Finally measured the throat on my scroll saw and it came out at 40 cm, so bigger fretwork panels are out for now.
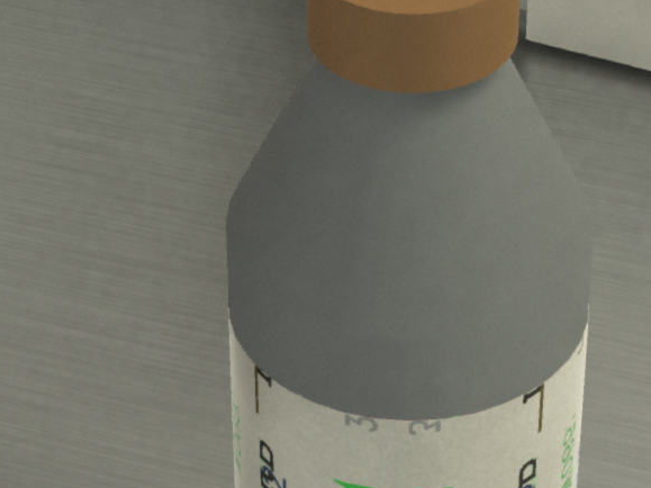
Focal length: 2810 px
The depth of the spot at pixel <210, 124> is 62.5 cm.
